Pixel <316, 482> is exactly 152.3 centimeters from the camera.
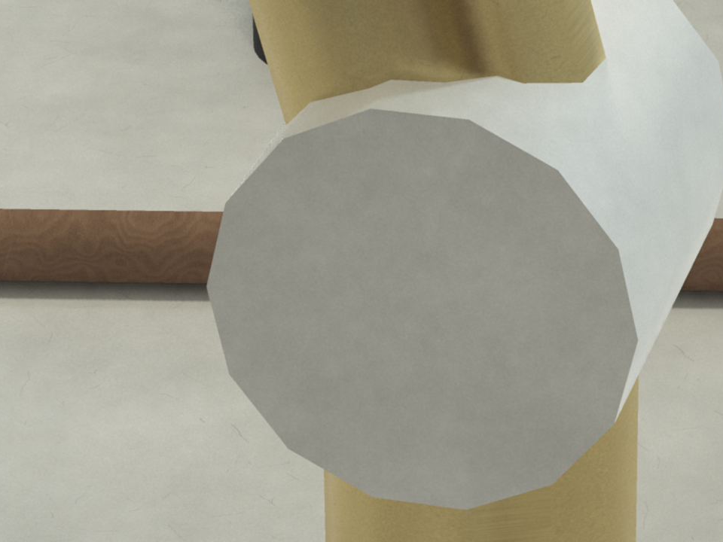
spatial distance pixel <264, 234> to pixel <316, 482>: 35.4 centimeters
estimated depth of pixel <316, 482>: 152.3 centimeters
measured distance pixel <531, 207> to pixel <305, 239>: 6.8 centimeters
